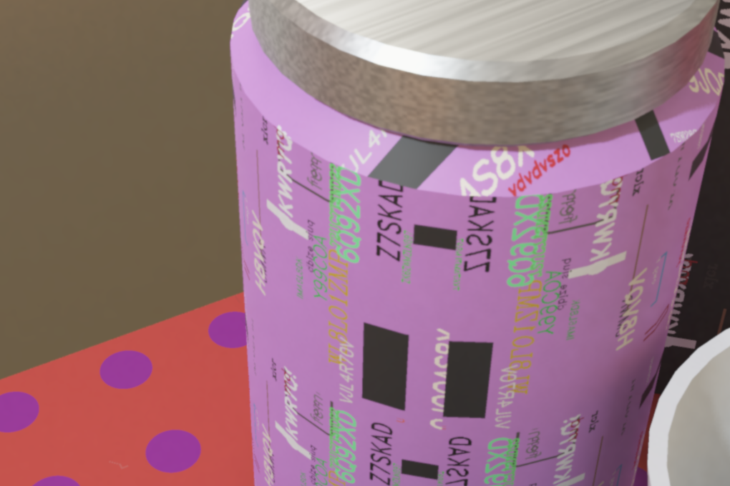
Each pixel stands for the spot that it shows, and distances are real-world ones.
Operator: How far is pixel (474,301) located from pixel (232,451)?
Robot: 0.123 m
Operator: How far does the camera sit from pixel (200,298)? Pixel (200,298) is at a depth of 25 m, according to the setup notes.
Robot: It looks closer to 0.823 m, so I'd double-check that 25 m.
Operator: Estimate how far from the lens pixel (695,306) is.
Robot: 0.324 m
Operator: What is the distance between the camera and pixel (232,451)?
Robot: 0.331 m
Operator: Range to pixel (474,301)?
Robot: 0.224 m
